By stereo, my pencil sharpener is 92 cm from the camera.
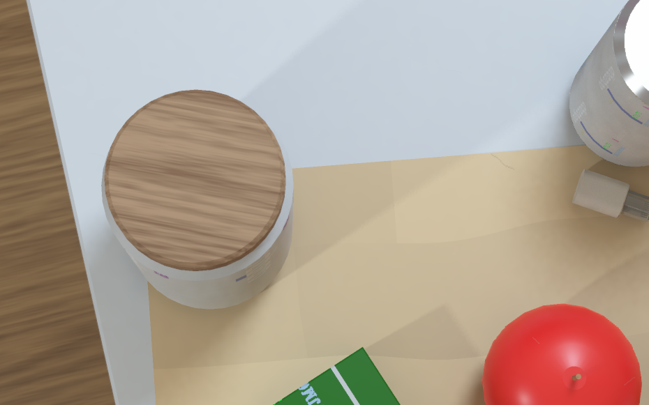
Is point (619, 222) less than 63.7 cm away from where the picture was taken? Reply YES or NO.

NO

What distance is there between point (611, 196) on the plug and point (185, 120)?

24.6 cm

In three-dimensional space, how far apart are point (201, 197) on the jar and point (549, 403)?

19.4 cm

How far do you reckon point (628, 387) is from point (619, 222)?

10.7 cm

